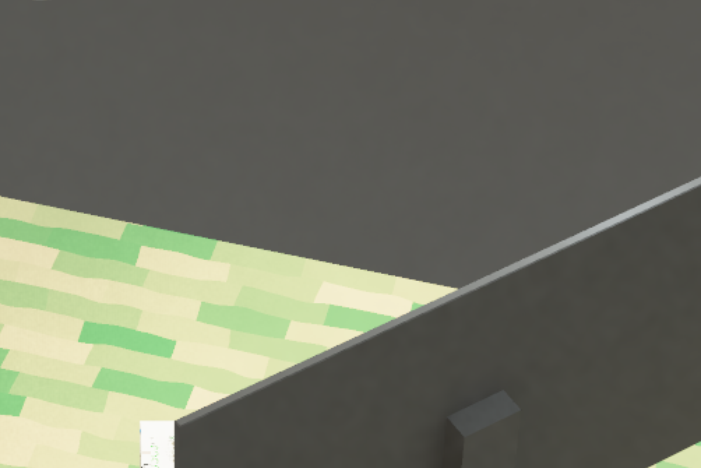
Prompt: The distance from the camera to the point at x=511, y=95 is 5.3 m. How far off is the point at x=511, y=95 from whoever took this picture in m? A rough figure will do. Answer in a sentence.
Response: The depth is 5.3 m.

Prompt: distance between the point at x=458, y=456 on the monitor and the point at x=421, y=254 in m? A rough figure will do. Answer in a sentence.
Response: It comes to 1.6 m.

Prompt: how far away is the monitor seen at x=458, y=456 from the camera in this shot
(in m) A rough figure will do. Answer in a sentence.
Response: That's 3.5 m.

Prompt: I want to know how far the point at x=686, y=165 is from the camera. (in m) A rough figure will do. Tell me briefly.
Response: 5.2 m from the camera.

